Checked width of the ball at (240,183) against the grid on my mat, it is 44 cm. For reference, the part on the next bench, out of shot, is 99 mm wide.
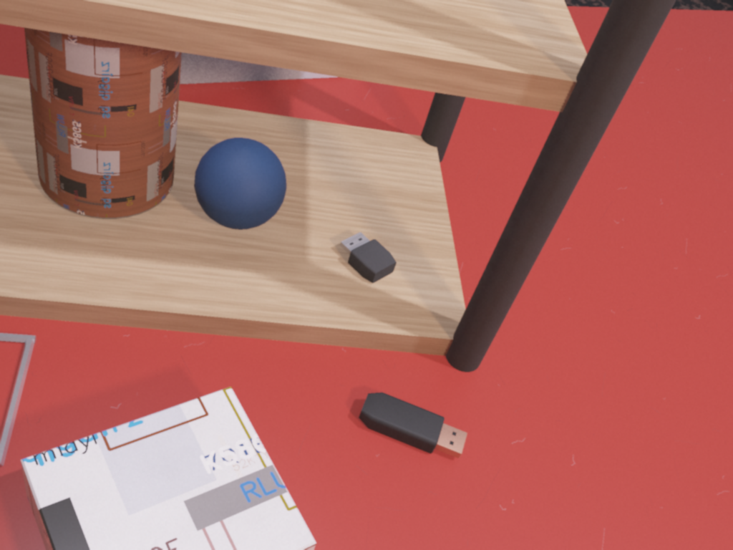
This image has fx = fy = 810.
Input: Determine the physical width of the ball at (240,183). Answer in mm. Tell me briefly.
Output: 44 cm can't be right. It looks like about 44 mm.
